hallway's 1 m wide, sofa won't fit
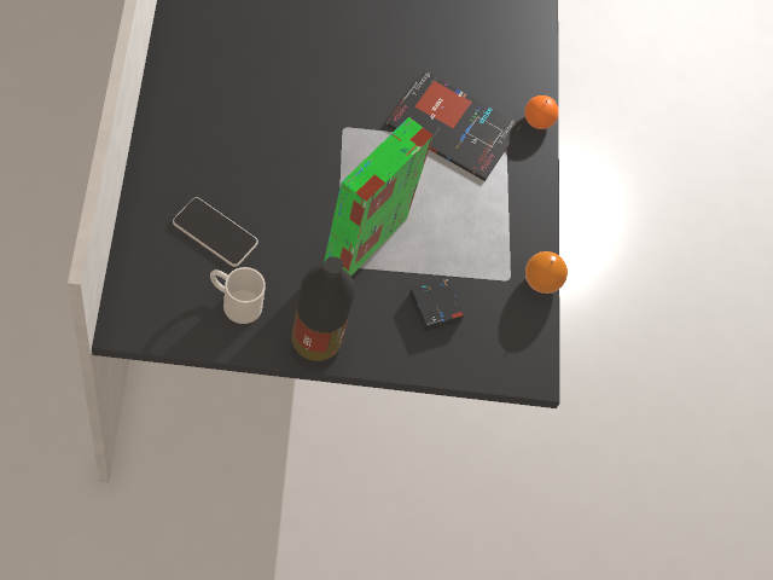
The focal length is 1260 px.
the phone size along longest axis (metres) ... 0.15
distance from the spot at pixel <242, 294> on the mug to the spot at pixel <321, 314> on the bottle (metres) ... 0.29
